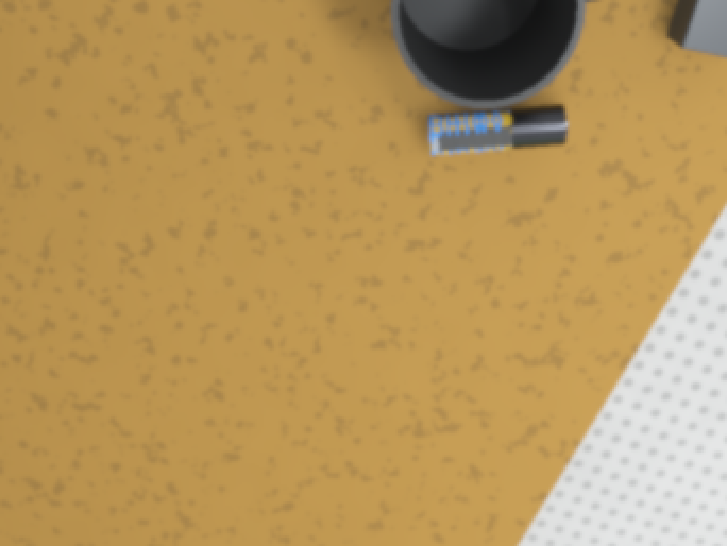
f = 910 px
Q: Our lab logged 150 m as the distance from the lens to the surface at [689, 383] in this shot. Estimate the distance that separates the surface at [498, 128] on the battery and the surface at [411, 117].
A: 4.8 centimetres.
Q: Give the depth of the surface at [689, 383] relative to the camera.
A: I think there's been a mix-up: it looks like 151.8 centimetres, not 150 m.
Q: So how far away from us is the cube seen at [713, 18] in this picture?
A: 42.5 centimetres.
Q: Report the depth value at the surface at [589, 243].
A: 50.9 centimetres.
